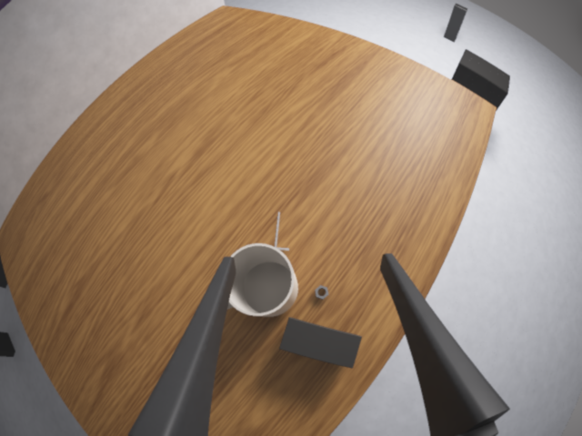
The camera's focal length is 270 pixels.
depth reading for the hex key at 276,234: 44.4 cm
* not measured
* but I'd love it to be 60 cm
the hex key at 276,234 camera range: 44.4 cm
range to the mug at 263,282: 41.5 cm
